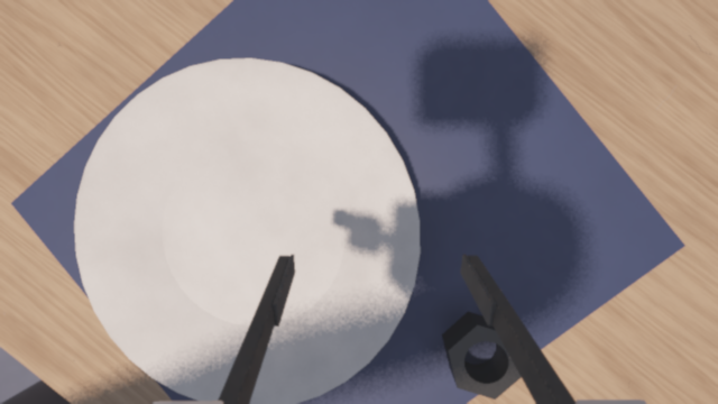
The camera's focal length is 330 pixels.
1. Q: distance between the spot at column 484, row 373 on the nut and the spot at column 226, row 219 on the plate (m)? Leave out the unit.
0.18
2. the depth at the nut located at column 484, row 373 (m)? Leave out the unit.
0.2
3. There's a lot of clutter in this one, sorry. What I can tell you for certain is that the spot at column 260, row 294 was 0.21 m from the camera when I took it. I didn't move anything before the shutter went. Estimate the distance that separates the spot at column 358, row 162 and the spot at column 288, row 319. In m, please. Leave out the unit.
0.11
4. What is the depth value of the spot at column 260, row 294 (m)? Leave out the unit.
0.21
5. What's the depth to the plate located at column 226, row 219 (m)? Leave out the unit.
0.21
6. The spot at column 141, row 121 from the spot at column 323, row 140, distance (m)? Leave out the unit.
0.11
